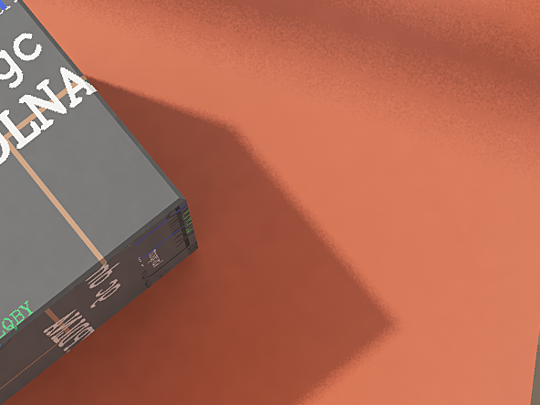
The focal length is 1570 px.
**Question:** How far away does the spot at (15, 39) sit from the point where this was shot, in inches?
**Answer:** 10.5 inches

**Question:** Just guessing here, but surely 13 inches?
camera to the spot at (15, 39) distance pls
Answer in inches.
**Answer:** 10.5 inches

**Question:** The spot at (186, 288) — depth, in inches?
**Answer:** 12 inches

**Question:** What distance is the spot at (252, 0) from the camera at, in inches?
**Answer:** 12.5 inches

